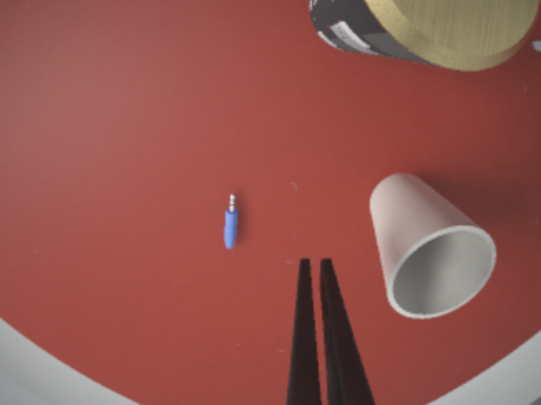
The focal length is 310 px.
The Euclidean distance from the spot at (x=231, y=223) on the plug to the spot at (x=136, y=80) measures 122 mm.
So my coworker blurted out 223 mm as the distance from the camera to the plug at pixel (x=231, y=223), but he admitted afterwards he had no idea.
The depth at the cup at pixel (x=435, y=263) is 187 mm.
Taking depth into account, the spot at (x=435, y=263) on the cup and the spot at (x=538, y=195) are 142 mm apart.
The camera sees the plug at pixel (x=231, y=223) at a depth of 227 mm.
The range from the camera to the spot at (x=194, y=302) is 283 mm.
